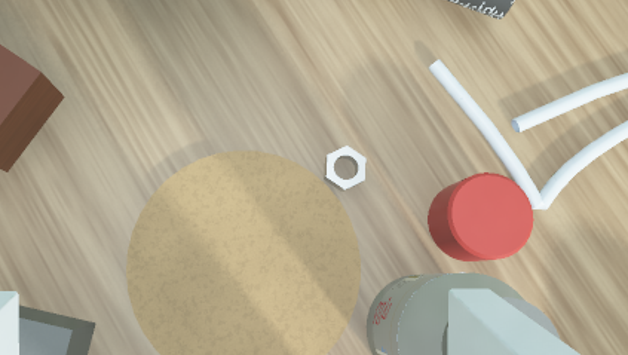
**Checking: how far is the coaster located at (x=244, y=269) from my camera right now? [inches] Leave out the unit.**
11.5

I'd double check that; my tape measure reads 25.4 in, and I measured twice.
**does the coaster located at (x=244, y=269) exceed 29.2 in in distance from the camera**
No.

